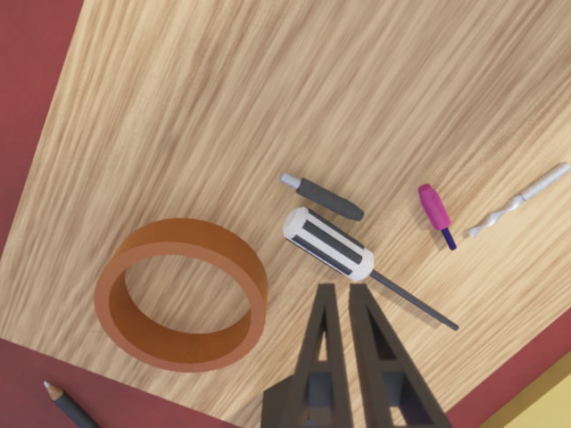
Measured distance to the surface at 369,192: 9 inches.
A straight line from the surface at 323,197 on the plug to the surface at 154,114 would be 4 inches long.
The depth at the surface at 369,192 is 9 inches.
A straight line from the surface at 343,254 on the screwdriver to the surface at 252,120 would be 3 inches long.
